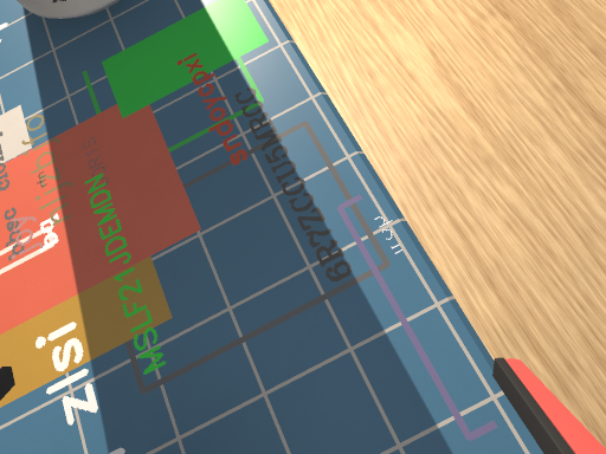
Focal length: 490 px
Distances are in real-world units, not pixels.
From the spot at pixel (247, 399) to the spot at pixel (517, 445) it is 2.6 in.
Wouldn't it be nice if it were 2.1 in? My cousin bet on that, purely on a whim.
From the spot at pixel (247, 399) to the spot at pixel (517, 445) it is 2.6 in.
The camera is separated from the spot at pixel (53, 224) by 6.4 in.
